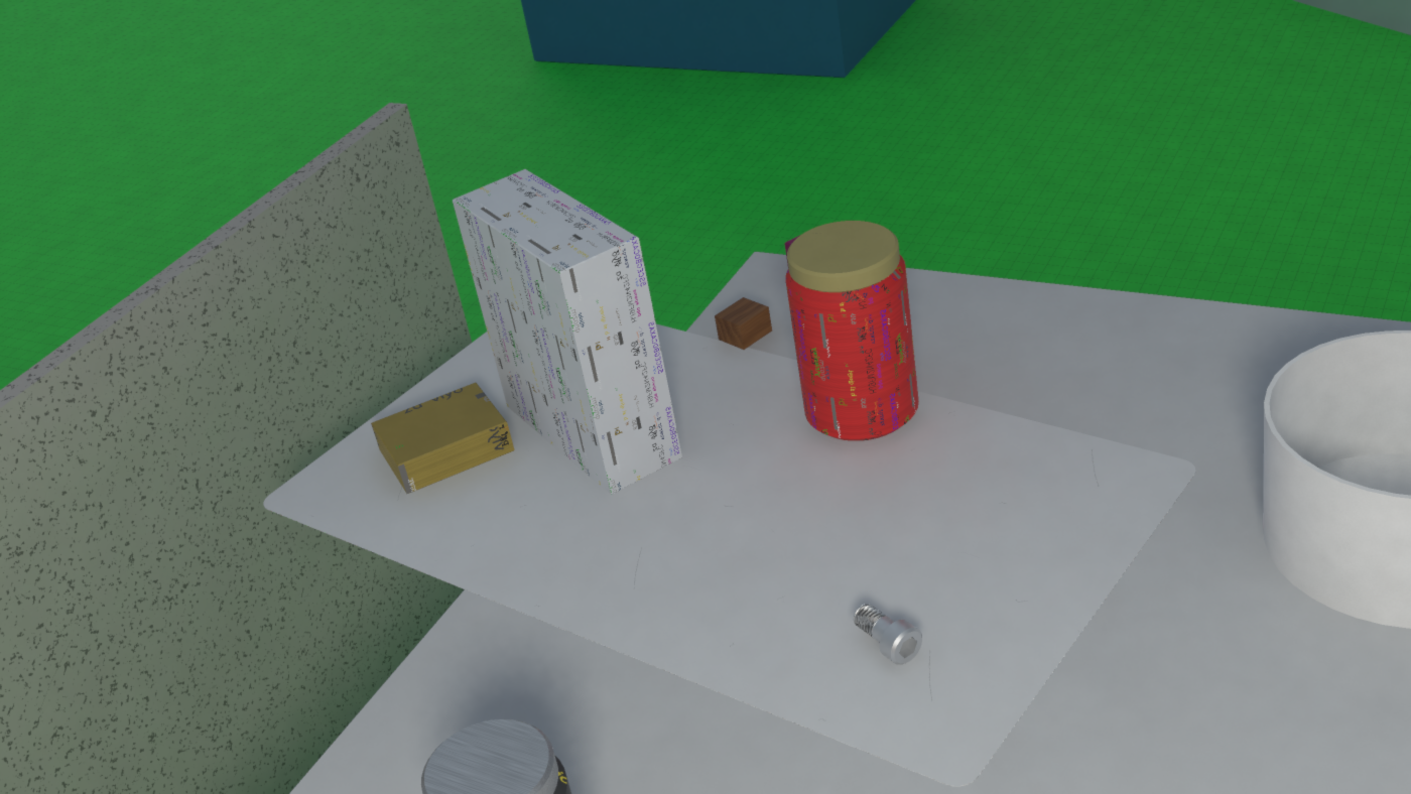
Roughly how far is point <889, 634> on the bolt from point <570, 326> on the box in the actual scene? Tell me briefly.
About 29.6 centimeters apart.

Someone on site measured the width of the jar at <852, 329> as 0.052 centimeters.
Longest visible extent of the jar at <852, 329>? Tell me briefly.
Roughly 15.3 centimeters.

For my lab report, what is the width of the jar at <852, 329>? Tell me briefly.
Roughly 8 centimeters. The 0.052 centimeters figure must have the wrong number or unit.

